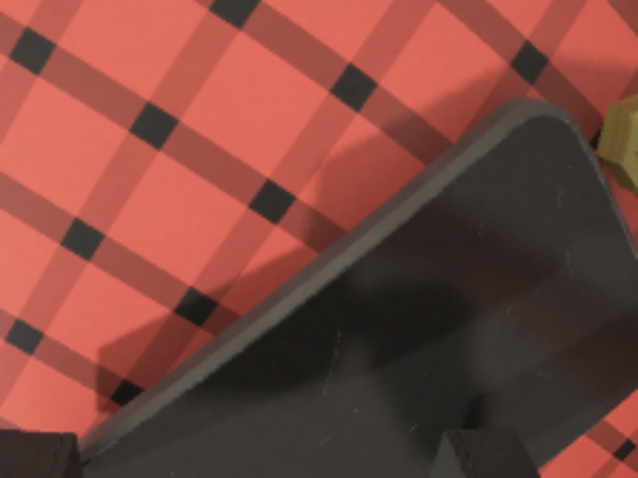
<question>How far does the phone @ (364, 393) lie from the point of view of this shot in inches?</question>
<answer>4.1</answer>
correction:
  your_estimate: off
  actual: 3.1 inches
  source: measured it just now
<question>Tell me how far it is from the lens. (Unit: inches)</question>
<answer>3.1</answer>
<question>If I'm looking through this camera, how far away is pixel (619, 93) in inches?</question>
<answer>3.1</answer>
